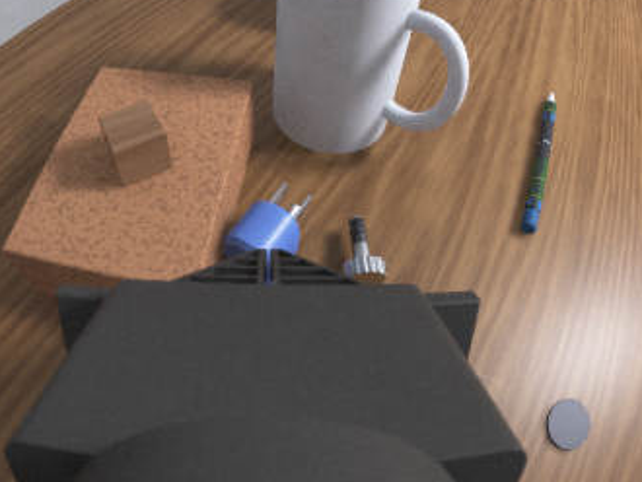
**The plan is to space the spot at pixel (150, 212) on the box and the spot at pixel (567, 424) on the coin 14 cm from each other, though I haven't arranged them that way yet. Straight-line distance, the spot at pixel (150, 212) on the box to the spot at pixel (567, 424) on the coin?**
20.5 cm

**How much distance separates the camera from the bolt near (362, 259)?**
20.3 cm

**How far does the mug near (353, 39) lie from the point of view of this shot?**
19.1 cm

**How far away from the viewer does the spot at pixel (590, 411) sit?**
19.4 cm

